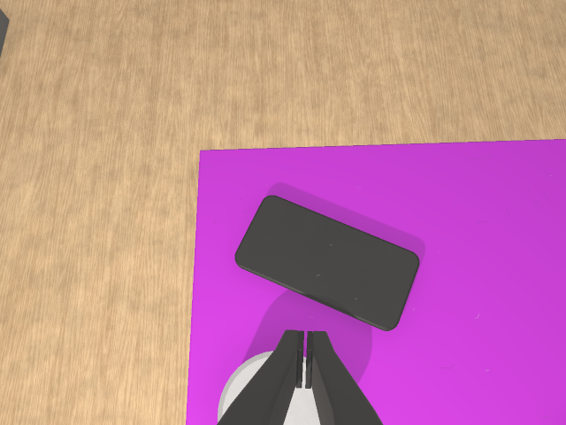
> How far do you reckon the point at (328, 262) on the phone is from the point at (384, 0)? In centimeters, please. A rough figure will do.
About 153 cm
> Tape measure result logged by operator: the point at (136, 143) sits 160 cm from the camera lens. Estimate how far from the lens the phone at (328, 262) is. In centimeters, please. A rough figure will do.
About 42 cm
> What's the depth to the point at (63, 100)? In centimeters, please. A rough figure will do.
About 168 cm
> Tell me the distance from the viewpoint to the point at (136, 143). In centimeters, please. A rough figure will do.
160 cm
